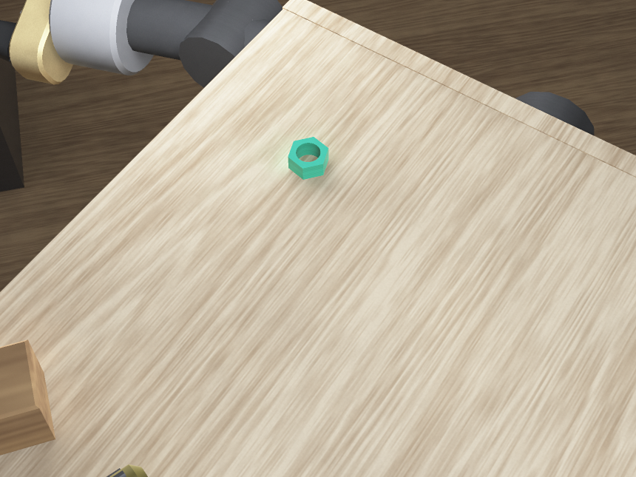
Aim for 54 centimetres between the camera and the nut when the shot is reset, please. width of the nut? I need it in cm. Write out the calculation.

Distance ≈ 37.7 cm
Endpoints: (288, 160), (327, 156)
Apparent size = √((327 − 288)² + (160 − 156)²) = 39 px
Focal length ≈ 1070 px
Actual size = distance × apparent size ÷ focal length = 37.7 × 39 ÷ 1070 = 1.4 cm
